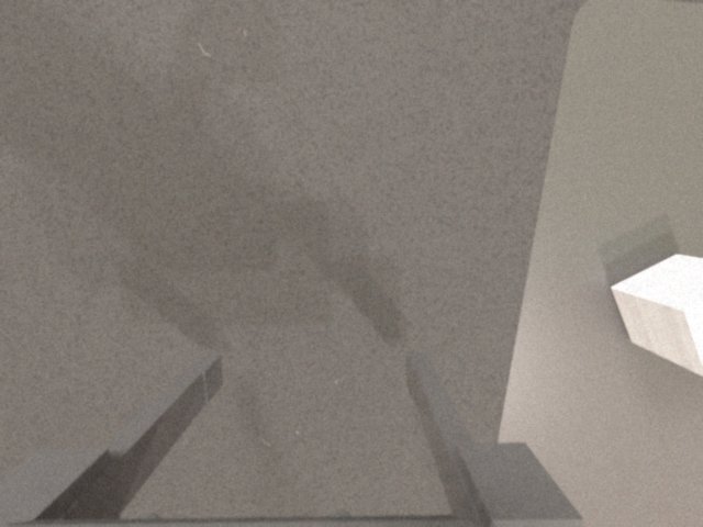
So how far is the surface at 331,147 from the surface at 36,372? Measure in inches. 8 inches
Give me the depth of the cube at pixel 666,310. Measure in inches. 5.1 inches
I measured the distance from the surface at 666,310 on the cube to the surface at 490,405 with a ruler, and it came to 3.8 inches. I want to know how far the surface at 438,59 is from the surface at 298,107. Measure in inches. 2.7 inches
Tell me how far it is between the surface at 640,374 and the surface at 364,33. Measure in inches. 9.4 inches
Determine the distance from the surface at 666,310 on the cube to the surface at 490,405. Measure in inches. 3.8 inches
